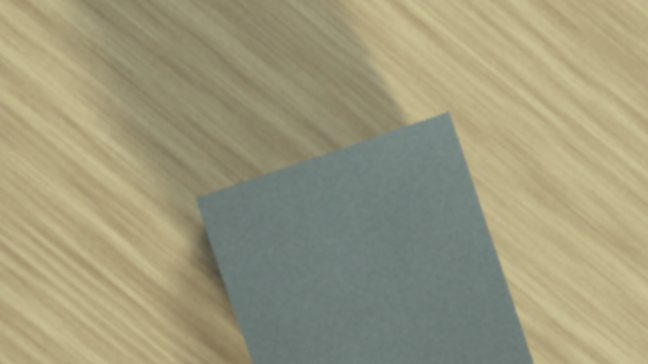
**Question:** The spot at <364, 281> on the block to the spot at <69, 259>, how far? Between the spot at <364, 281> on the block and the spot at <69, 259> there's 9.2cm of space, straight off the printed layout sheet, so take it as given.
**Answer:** In the real scene, the spot at <364, 281> on the block and the spot at <69, 259> are separated by 9.2cm, point to point.

